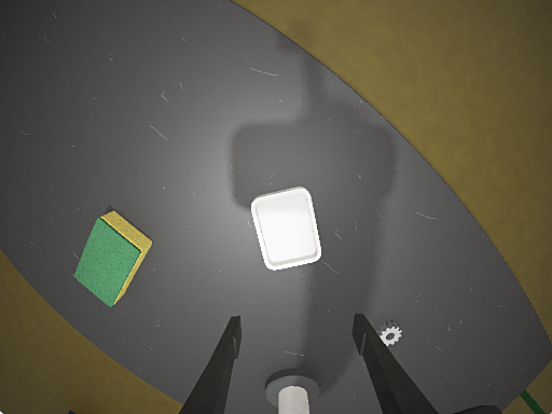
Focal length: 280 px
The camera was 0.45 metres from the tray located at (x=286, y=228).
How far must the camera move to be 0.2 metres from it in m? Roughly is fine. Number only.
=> 0.25
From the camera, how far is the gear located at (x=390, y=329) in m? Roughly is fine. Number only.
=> 0.48
